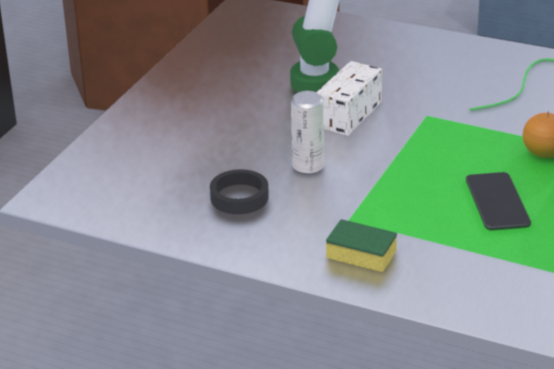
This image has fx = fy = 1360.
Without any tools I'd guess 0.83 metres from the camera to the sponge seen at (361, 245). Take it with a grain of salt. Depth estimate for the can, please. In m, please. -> 2.23
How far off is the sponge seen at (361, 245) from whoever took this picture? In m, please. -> 2.04
